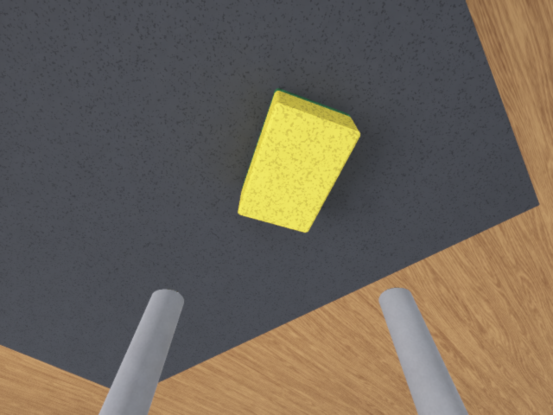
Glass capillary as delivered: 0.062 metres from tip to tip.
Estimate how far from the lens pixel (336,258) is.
0.333 metres
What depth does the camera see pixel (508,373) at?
2.113 metres
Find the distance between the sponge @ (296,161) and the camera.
0.218 metres
